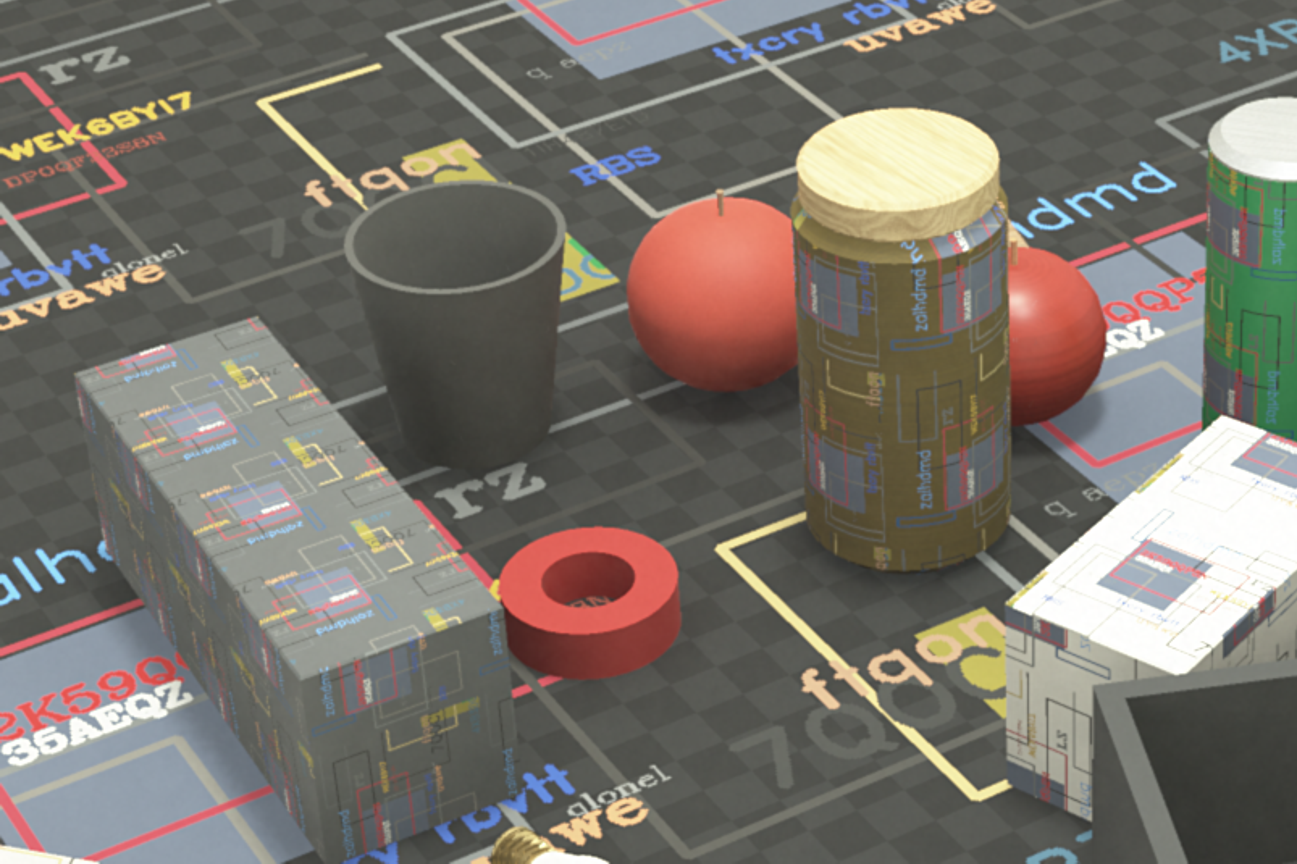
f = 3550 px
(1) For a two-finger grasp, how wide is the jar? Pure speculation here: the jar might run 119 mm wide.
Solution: 70 mm
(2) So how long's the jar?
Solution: 159 mm
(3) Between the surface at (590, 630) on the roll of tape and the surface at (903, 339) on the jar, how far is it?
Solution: 141 mm
